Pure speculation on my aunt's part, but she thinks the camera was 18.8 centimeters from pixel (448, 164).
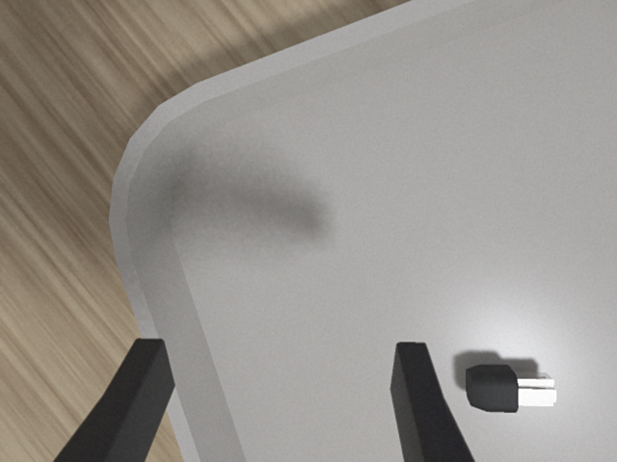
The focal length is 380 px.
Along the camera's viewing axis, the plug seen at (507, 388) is 15.8 centimeters out.
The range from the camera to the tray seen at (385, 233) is 17.3 centimeters.
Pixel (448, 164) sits 16.6 centimeters from the camera.
